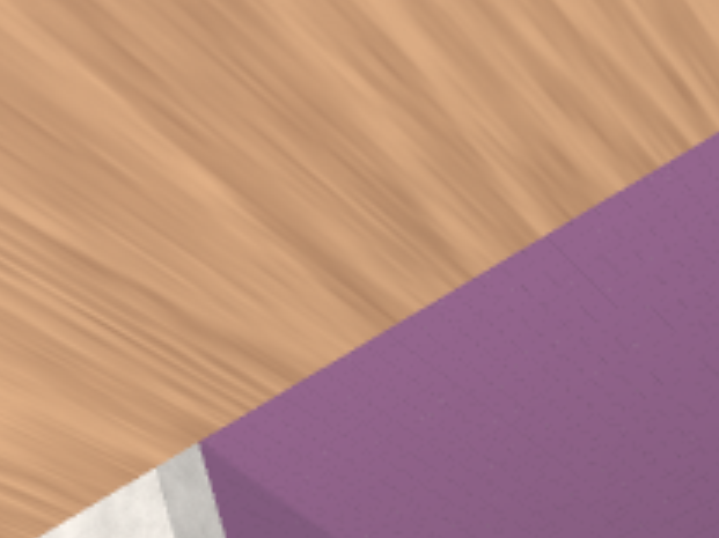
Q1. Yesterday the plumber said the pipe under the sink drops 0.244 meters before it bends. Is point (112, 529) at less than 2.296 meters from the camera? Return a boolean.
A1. True

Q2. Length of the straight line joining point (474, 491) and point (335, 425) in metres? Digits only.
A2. 0.347

